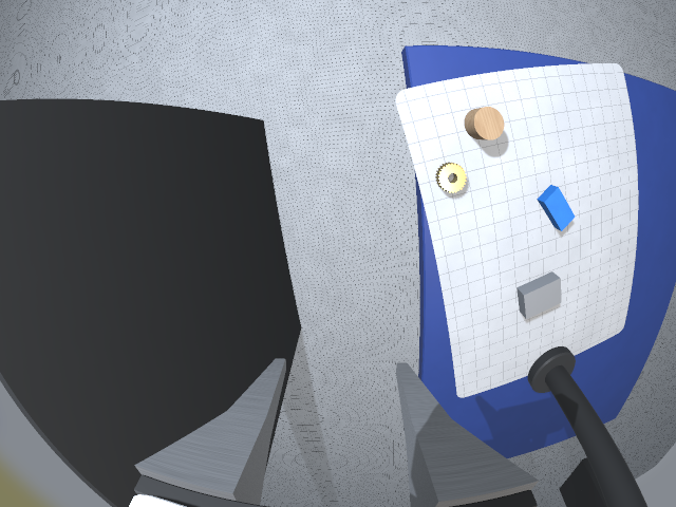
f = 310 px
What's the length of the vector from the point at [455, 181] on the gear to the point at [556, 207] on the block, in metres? roughly 0.138m
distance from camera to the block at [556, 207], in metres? roughly 0.302m
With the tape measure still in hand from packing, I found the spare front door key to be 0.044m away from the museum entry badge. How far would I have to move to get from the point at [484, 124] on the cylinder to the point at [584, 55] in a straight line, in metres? roughly 1.123m
